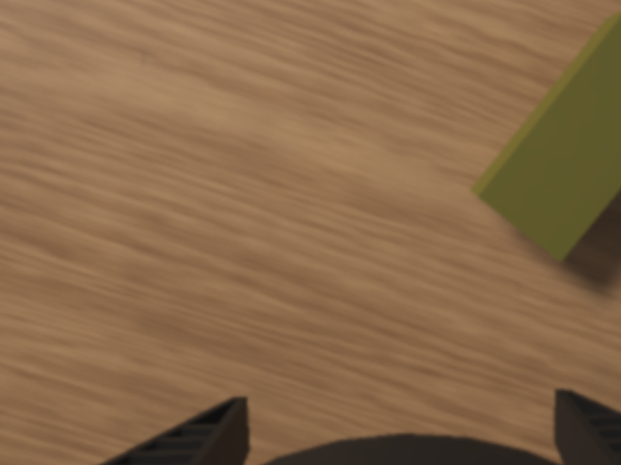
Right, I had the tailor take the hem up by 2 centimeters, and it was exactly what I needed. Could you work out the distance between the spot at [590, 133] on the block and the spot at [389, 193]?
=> 7.2 centimeters
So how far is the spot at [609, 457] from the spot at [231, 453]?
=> 7.5 centimeters
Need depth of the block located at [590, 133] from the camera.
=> 21.7 centimeters
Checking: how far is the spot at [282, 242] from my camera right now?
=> 25.7 centimeters
